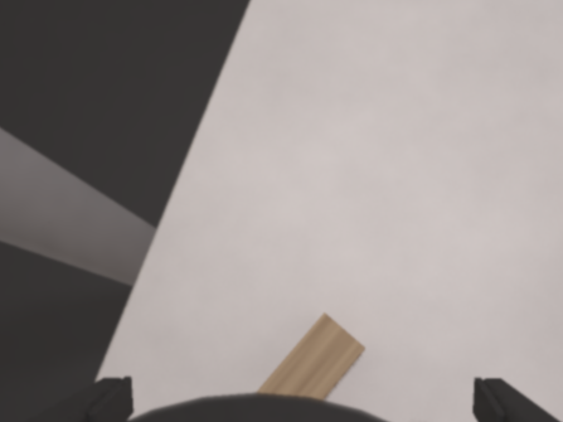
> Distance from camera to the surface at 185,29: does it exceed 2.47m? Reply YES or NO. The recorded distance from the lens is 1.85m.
NO
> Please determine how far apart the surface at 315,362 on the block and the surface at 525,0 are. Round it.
0.3m
